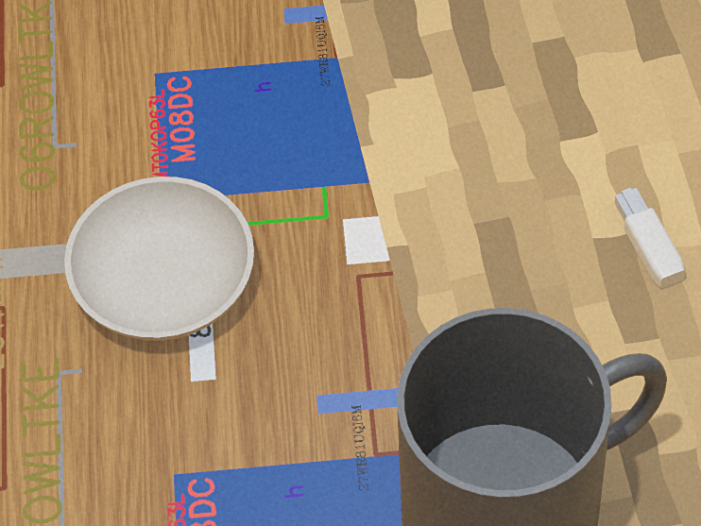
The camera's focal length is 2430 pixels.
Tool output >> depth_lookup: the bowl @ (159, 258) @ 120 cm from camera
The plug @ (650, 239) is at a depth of 119 cm.
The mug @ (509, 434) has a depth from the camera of 114 cm.
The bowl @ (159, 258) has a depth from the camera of 120 cm.
